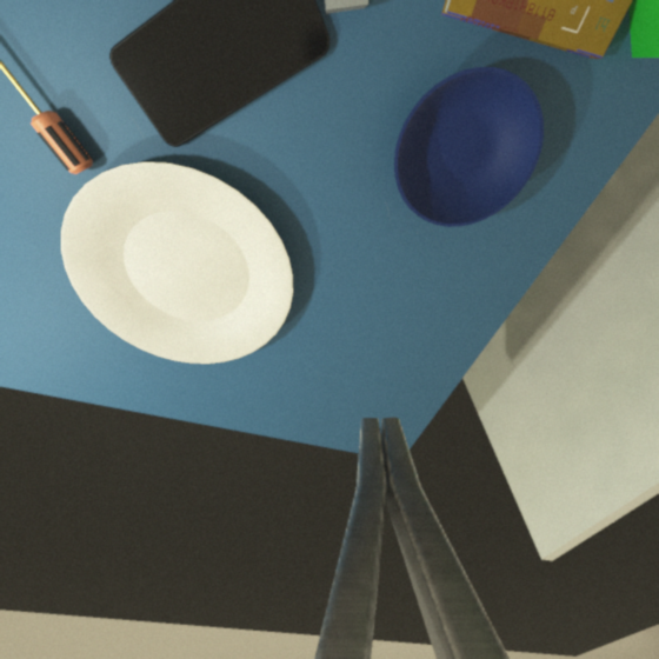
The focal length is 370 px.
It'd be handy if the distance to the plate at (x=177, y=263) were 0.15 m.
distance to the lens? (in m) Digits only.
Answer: 0.393
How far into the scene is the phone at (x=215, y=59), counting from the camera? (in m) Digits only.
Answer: 0.287
